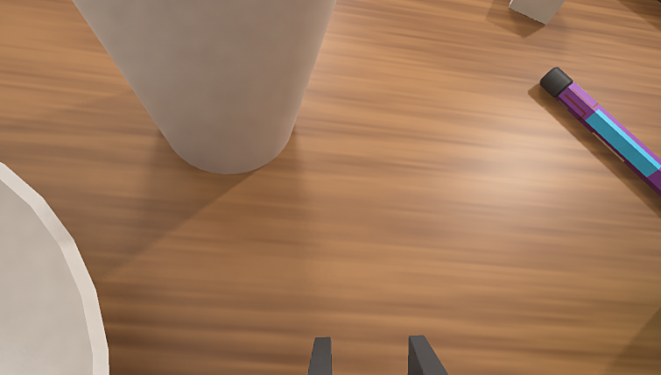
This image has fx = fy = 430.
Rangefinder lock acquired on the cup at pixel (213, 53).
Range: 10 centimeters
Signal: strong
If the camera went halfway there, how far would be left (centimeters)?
5 centimeters
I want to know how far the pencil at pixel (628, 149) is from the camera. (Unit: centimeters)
approximately 20.2 centimeters
